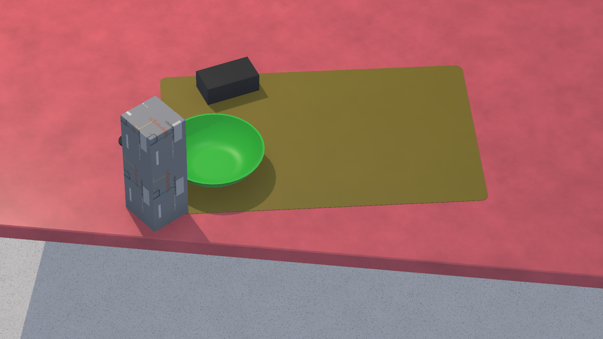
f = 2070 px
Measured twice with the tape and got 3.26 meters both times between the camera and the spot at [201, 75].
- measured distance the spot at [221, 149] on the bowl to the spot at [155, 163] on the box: 0.23 meters
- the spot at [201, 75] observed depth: 3.26 meters
